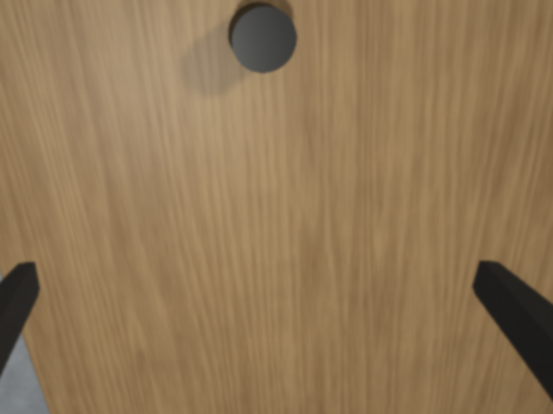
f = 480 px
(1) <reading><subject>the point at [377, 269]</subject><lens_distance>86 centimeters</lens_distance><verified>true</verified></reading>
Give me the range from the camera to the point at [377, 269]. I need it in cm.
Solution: 86 centimeters
